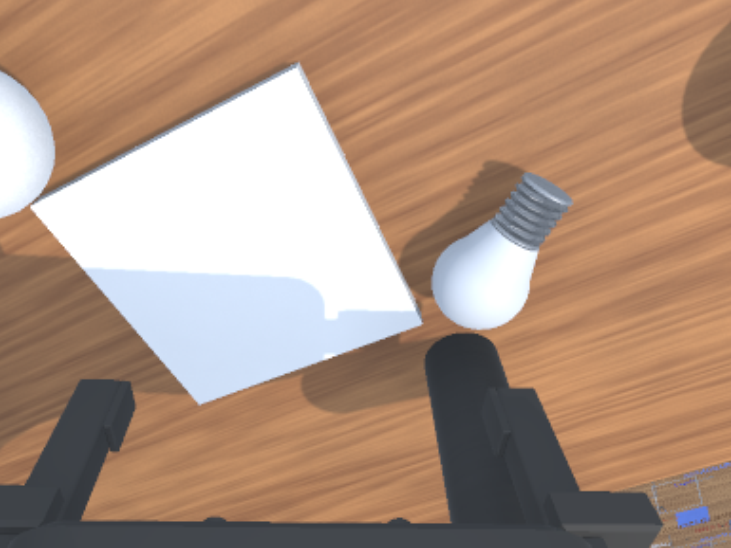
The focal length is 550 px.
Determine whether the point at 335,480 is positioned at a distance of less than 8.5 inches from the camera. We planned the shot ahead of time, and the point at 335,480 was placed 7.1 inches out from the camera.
Yes
